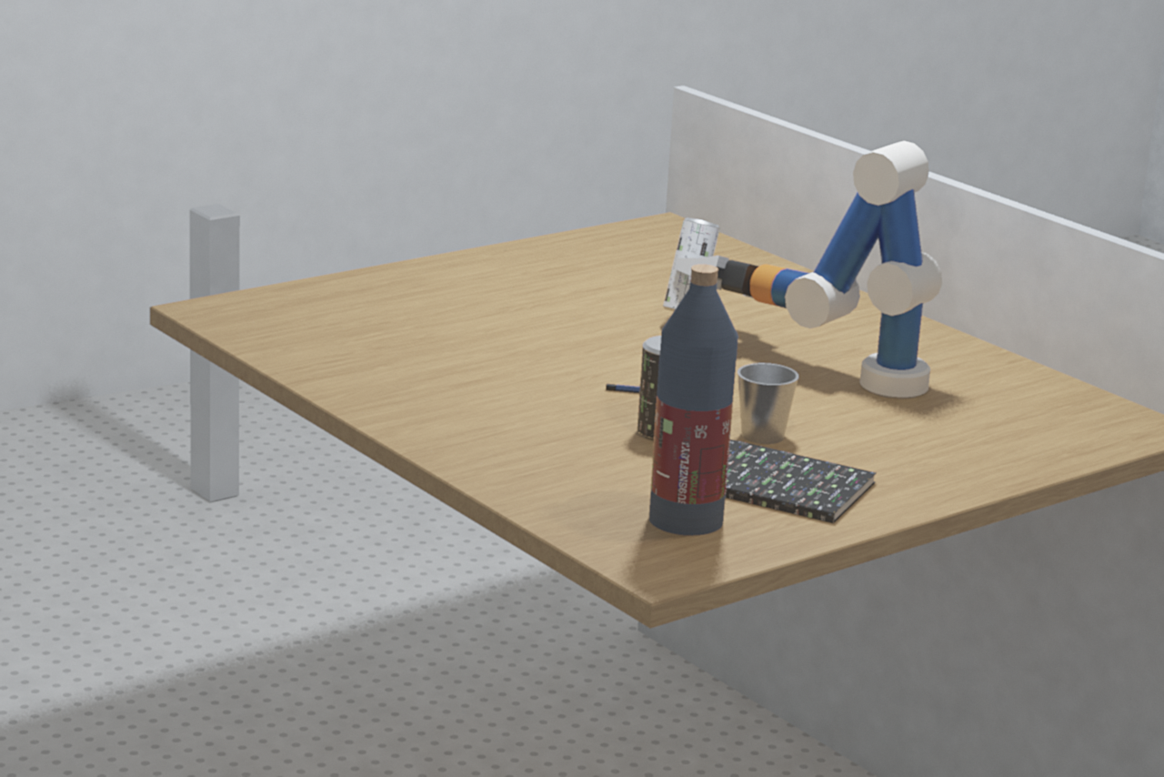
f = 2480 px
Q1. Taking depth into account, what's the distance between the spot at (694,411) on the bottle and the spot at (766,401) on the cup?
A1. The segment joining the spot at (694,411) on the bottle and the spot at (766,401) on the cup has a length of 0.32 metres.

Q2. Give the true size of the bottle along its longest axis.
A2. The true length of the bottle, not its pixel size, is 0.32 metres.

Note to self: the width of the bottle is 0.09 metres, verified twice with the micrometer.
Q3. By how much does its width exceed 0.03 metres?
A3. Going by the figure you gave, it's 0.06 metres.

